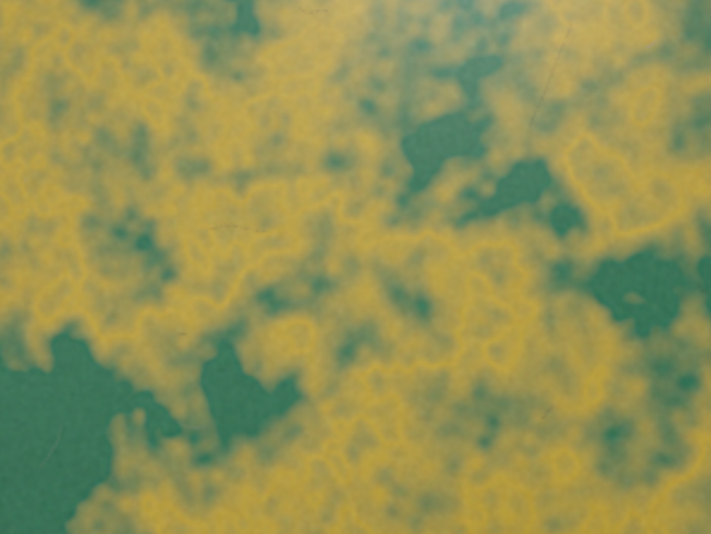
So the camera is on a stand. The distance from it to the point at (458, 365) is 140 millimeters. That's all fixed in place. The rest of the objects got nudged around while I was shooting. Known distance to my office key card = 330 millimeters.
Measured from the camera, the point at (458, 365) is 140 millimeters away.
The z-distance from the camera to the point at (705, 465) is 131 millimeters.
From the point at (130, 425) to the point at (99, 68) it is 57 millimeters.
